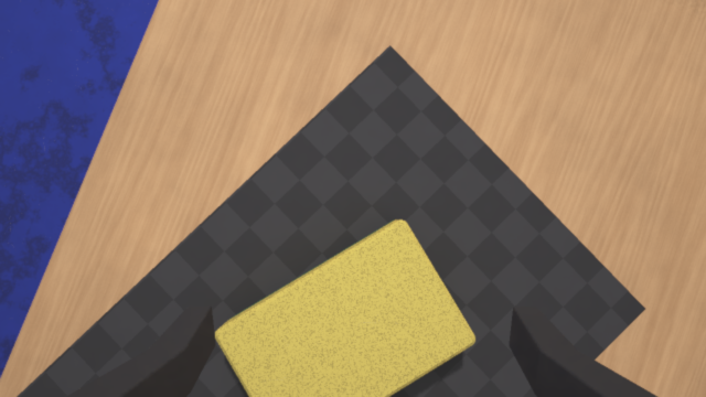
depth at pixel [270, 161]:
253 millimeters
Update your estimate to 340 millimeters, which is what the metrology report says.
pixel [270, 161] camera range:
340 millimeters
